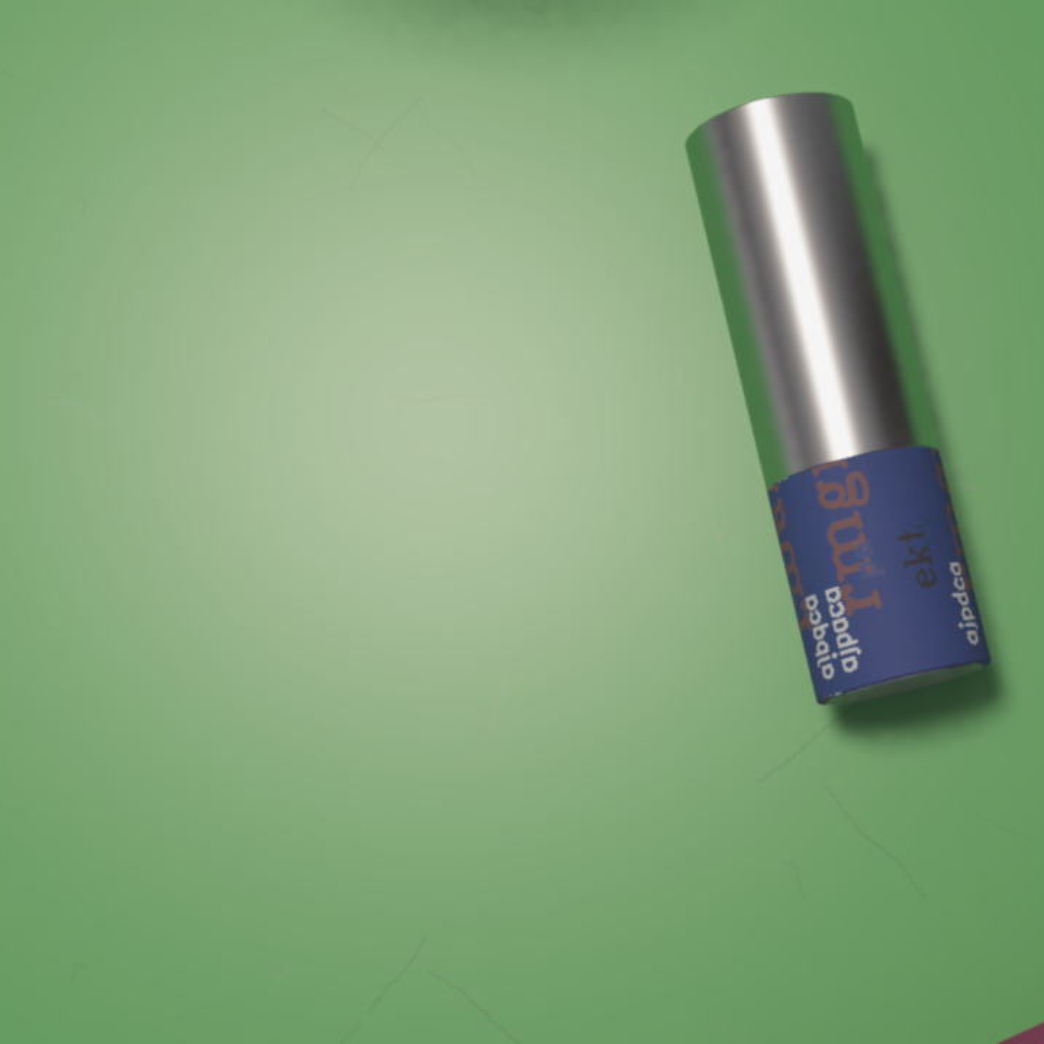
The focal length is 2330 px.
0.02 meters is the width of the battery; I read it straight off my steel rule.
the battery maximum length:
0.069 meters
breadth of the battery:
0.02 meters
